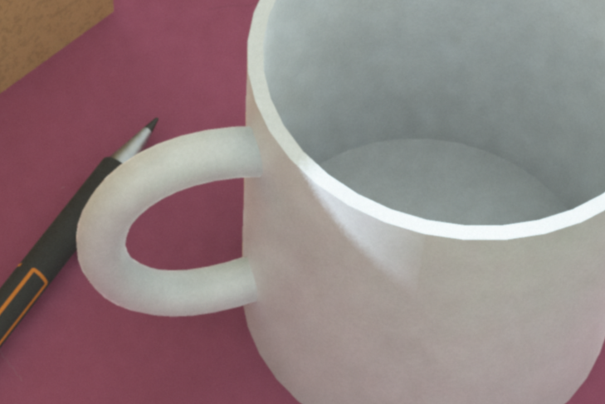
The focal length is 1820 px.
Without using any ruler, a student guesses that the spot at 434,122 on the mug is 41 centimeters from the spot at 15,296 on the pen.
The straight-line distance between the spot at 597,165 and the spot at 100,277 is 11.6 centimeters.
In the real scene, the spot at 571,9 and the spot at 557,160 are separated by 4.9 centimeters, point to point.
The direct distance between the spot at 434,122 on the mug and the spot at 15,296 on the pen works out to 10.7 centimeters.
